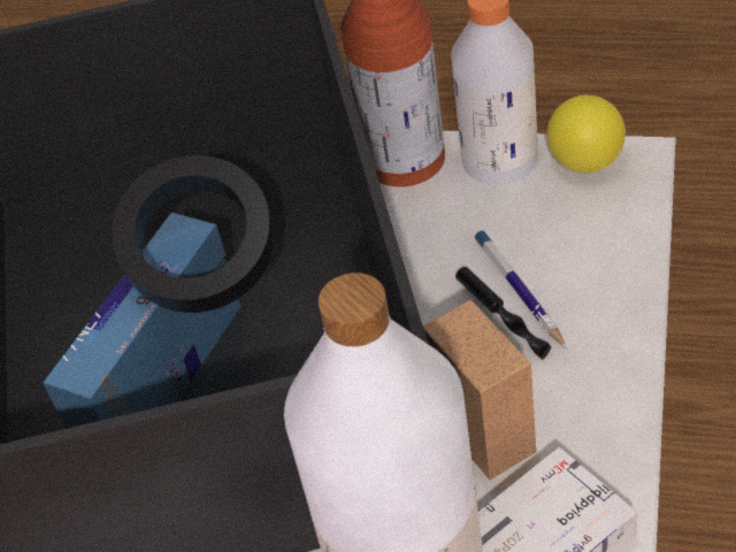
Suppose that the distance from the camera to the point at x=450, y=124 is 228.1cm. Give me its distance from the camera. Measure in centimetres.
228.1 cm, going by the figure you gave.
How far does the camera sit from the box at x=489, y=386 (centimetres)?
Depth: 83.6 cm.
